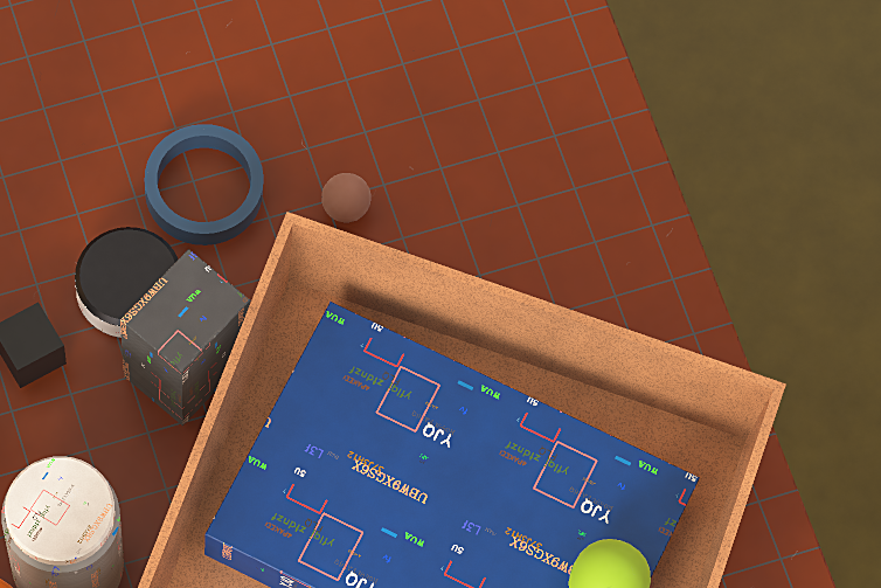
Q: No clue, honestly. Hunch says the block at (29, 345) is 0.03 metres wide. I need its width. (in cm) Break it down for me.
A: Distance ~ 234.3 cm
Edges: (3, 358), (55, 331)
Size in pixels = sqrt((55 - 3)**2 + (358 - 331)**2) = 59 px
Focal length ~ 2980 px
Real size = distance * size in pixels / focal length = 234.3 * 59 / 2980 = 4.6 cm
